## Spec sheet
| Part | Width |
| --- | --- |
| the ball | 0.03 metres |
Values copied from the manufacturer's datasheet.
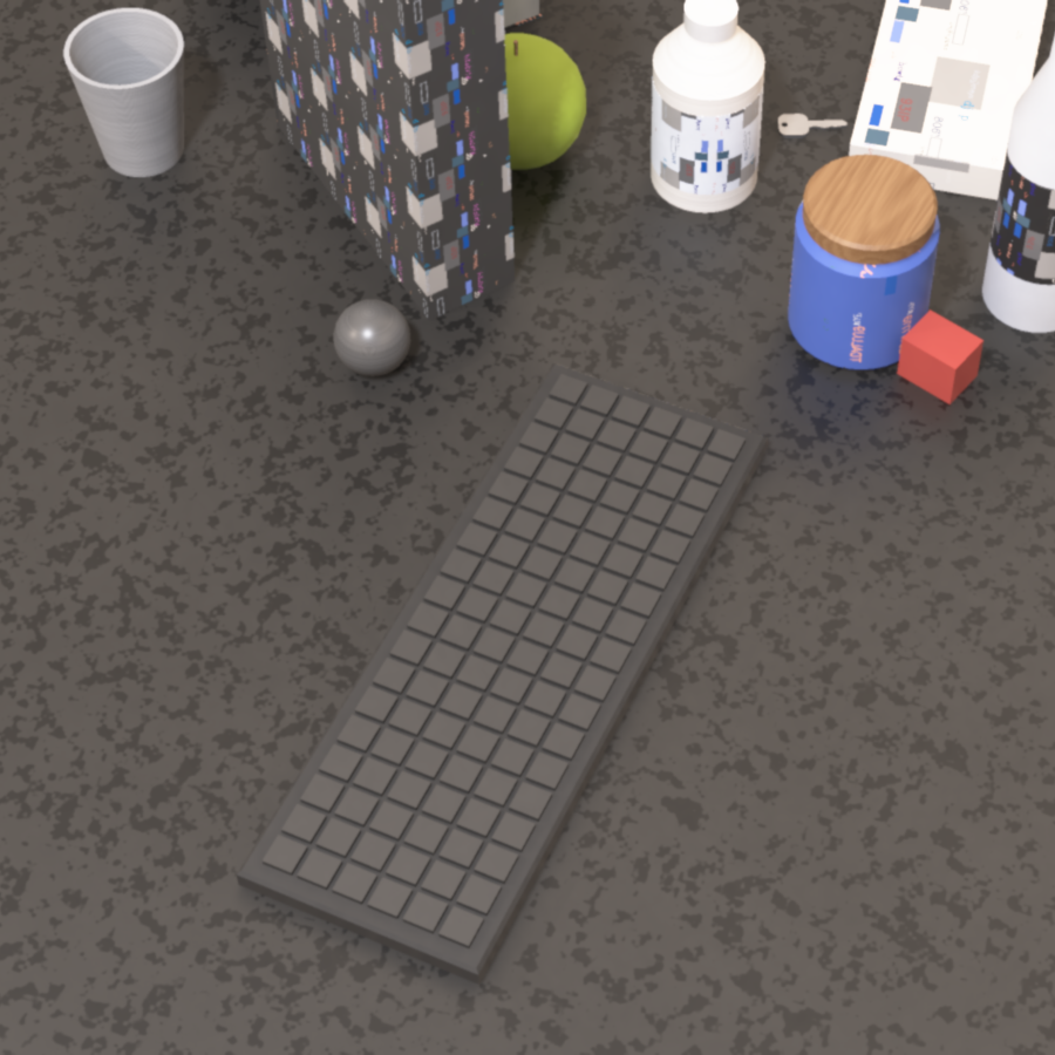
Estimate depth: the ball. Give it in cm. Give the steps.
Physical span ≈ 3.0 cm (from the question)
Edge pixels: (334, 337), (409, 337)
Span in pixels = 409 − 334 = 75 px
Focal length ≈ 2560 px
Distance = focal length × physical span / span in pixels = 2560 × 3.0 / 75 = 102.4 cm
